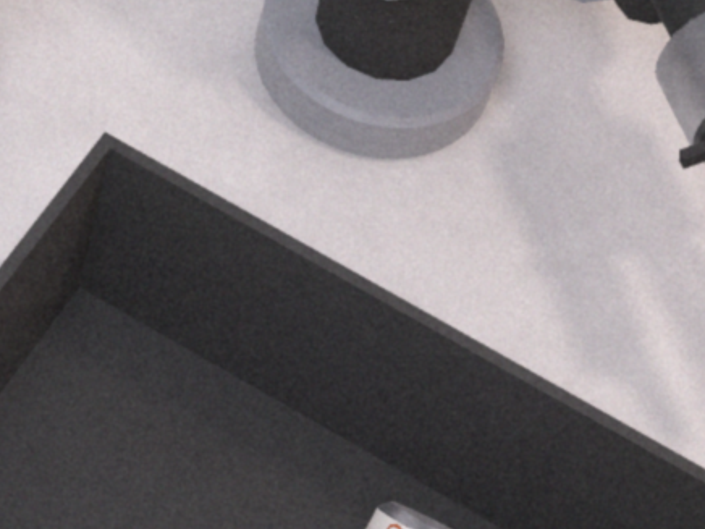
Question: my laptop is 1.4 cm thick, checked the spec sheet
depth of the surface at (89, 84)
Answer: Around 147 cm.

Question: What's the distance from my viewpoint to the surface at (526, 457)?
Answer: Estimated at 132 cm.

